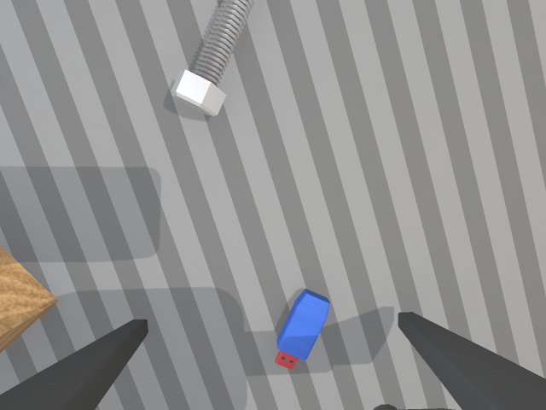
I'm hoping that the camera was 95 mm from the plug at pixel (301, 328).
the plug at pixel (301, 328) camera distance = 113 mm
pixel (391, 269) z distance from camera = 120 mm
